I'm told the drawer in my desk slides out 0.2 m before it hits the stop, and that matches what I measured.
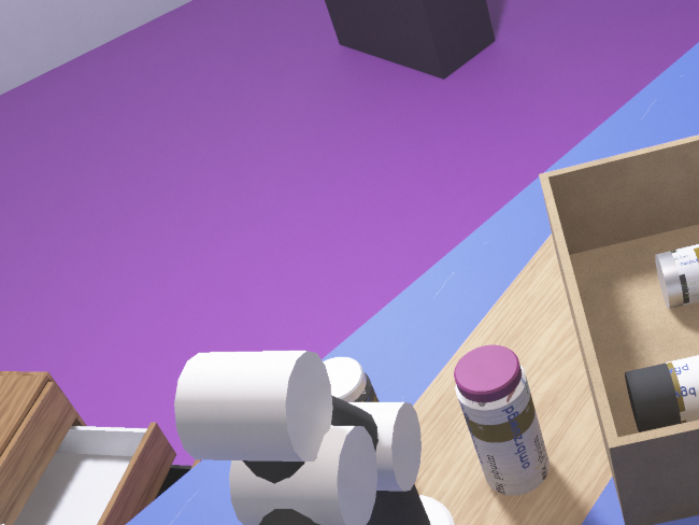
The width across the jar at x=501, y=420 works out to 0.061 m.
